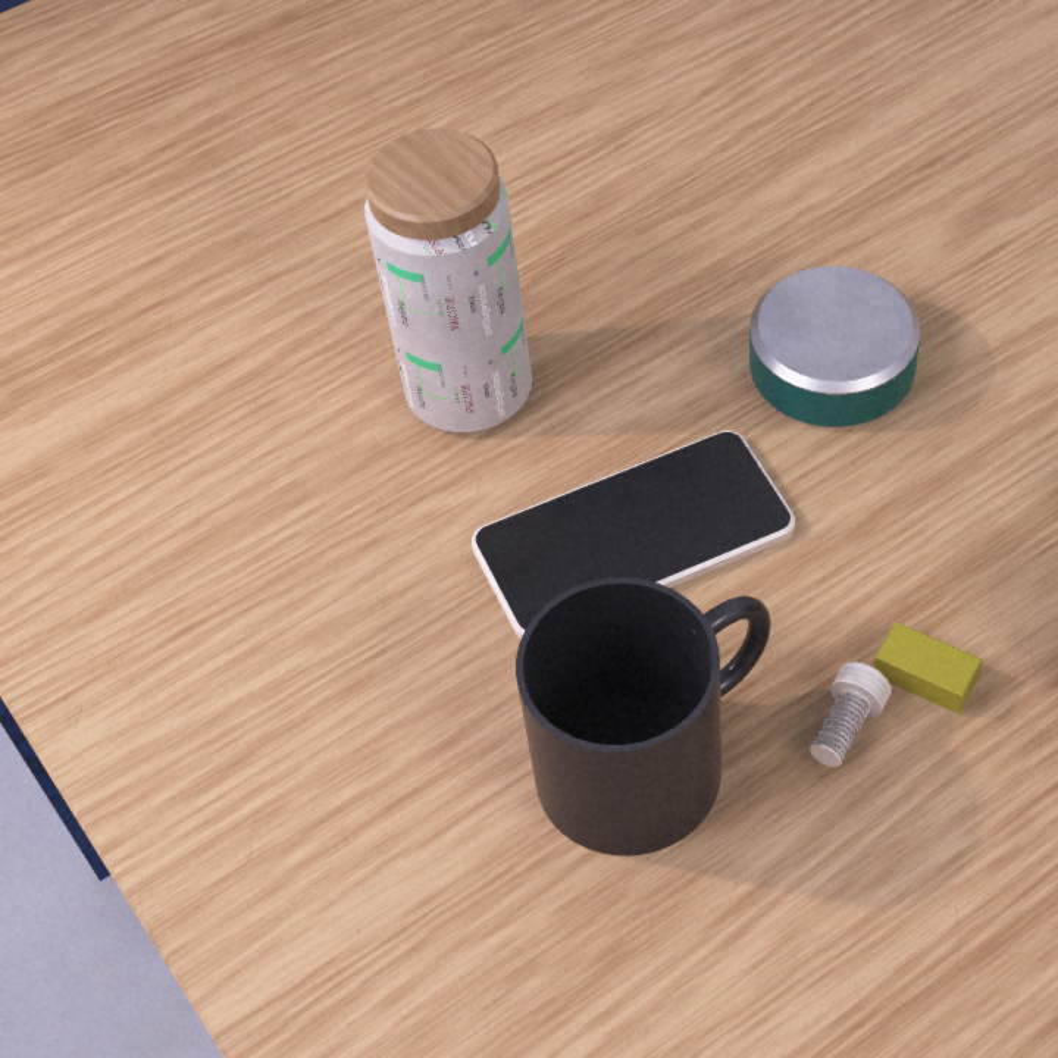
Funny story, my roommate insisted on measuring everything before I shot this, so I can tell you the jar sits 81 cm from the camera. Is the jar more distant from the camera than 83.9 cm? No
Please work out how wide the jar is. 6 cm
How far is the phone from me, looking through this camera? 85.8 cm
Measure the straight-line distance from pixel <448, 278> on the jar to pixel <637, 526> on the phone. 14.1 cm
